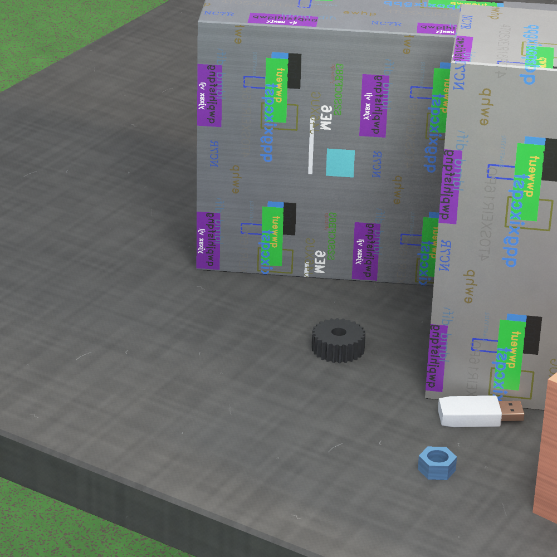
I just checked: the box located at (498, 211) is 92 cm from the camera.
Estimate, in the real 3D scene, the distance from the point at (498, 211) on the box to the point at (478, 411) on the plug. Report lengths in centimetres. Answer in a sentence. I get 10.6 cm.
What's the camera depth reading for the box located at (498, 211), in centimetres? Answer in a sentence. No need to estimate: it's 92 cm.
